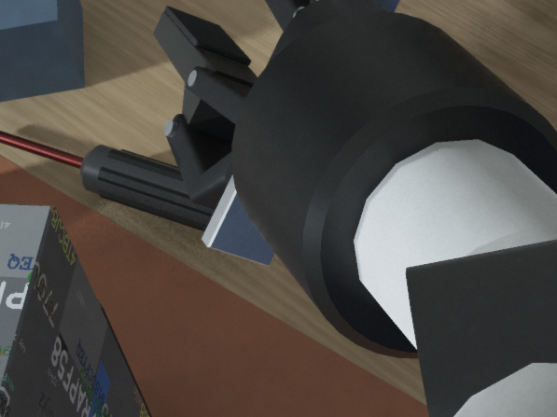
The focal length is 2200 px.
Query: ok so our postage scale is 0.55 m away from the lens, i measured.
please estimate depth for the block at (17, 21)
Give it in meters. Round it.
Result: The camera is 0.83 m from the block at (17, 21).
